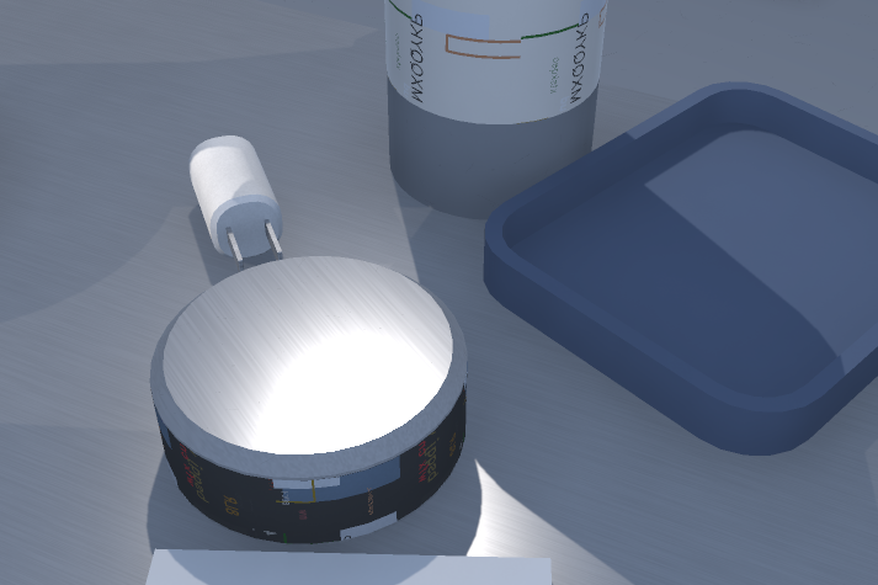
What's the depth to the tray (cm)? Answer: The depth is 39.8 centimeters.
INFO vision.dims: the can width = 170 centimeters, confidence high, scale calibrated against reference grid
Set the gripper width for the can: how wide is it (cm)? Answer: It looks closer to 8.1 centimeters, so I'd double-check that 170 centimeters.
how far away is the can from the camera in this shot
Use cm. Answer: Around 29.9 centimeters.
